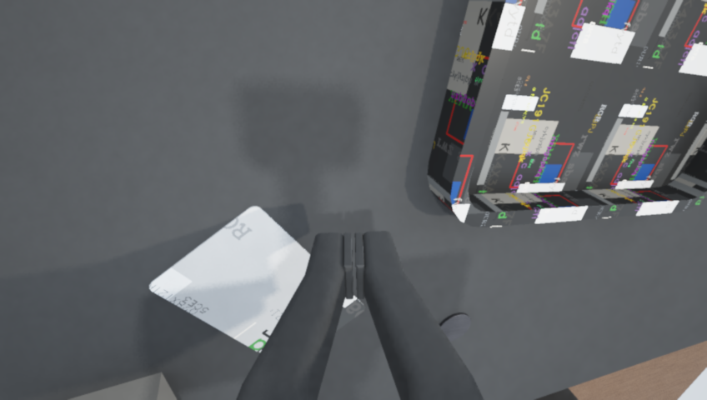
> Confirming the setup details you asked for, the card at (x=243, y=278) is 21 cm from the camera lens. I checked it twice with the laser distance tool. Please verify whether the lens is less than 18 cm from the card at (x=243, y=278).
No.
